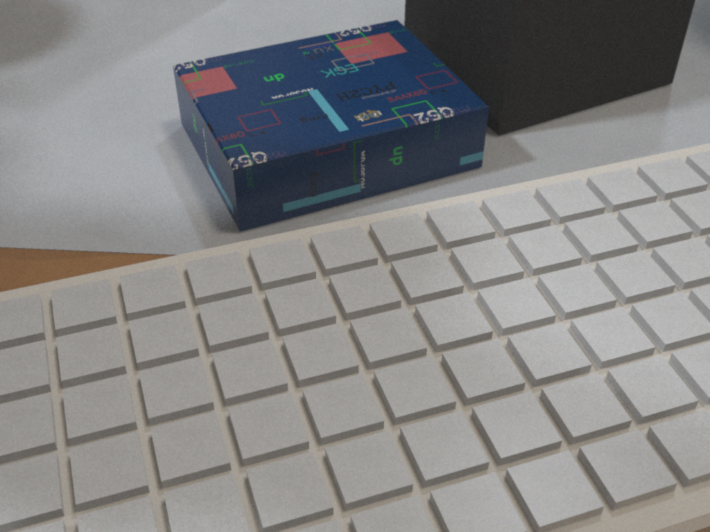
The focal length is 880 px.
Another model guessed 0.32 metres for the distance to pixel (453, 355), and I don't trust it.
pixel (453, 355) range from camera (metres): 0.228
